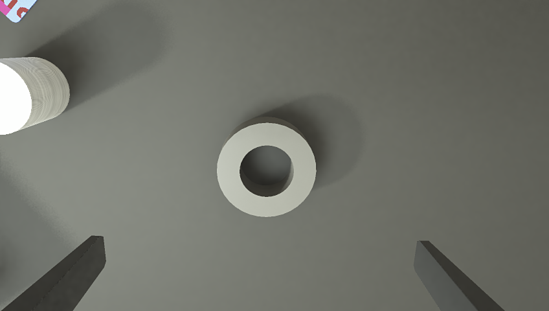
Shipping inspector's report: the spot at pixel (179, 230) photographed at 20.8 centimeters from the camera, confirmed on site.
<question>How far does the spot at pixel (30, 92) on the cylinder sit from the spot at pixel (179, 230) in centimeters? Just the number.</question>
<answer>10</answer>
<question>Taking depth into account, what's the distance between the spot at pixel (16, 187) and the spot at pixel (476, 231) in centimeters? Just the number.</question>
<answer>25.9</answer>
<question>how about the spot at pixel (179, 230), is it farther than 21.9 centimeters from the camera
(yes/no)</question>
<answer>No.</answer>
